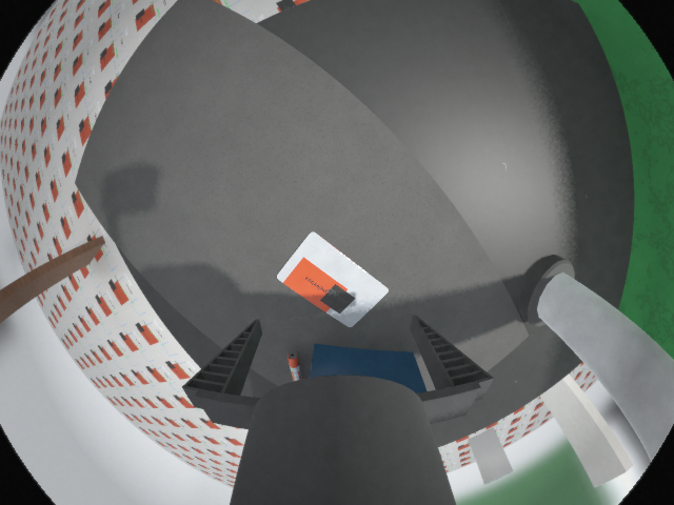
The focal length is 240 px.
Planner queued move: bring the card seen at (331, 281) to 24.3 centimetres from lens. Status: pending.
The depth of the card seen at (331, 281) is 20.1 centimetres.
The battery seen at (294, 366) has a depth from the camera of 22.5 centimetres.
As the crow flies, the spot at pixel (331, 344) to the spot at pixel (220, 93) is 25.5 centimetres.
